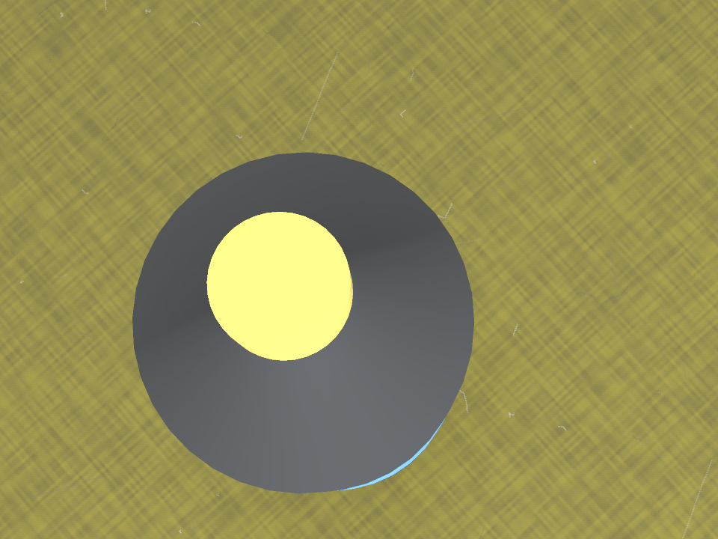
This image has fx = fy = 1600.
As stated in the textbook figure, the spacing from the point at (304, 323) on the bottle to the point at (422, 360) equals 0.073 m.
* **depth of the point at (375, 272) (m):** 0.431
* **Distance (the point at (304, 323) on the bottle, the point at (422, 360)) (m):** 0.073
